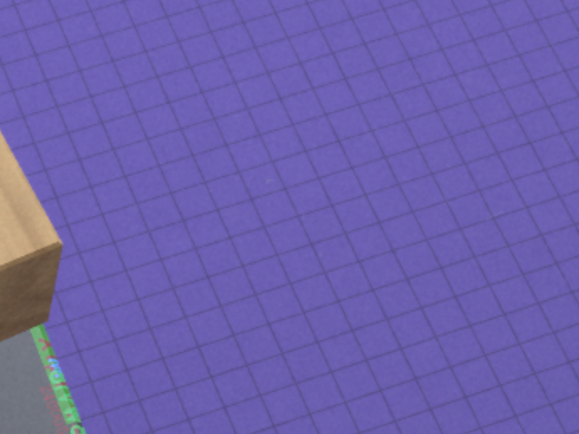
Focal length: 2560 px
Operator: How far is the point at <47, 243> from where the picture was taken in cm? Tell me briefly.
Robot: About 74.3 centimetres from the camera.
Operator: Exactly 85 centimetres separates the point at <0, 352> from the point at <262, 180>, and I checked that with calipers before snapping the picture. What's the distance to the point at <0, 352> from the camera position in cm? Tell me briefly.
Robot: Depth: 97.3 centimetres.
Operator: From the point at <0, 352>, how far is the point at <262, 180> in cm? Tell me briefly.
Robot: Using the given value, 85 centimetres.
